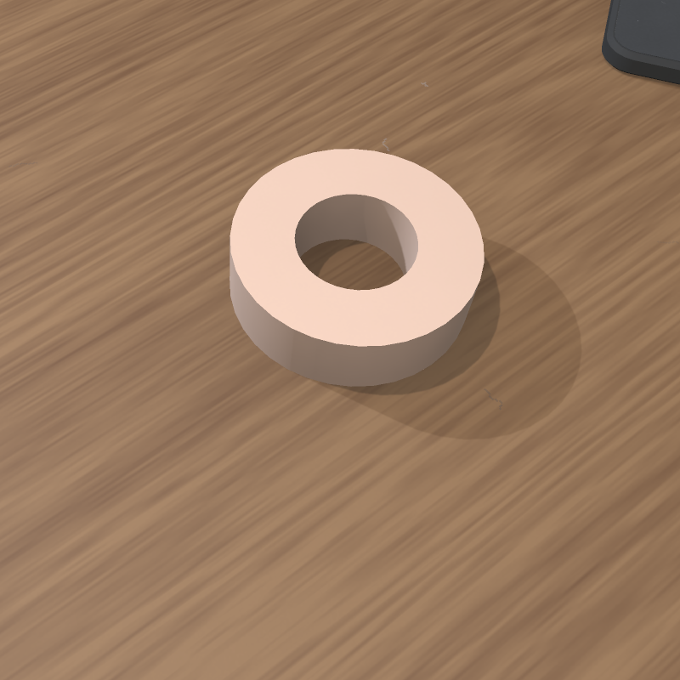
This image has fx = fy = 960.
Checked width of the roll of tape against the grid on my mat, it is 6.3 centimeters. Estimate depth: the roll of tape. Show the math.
Actual size = 6.3 cm (as stated)
Edges: (229, 267), (482, 267)
Apparent size = 482 - 229 = 253 px
Distance from the camera = focal length * actual size / apparent size = 960 * 6.3 / 253 = 23.9 cm
